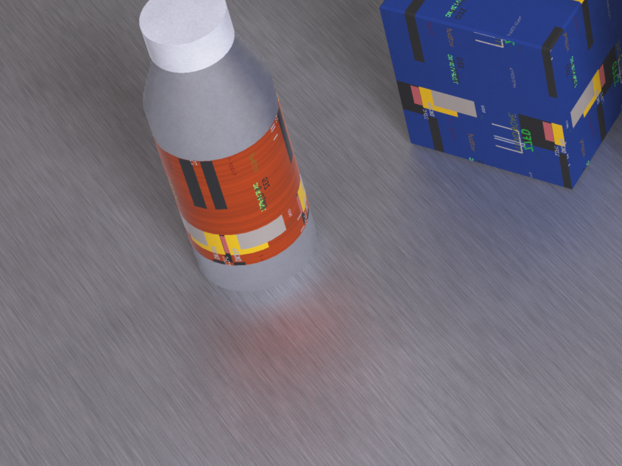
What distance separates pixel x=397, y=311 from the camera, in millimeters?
823 millimeters
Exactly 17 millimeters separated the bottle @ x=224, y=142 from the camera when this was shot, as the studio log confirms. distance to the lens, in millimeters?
Roughly 785 millimeters. The 17 millimeters figure must have the wrong number or unit.
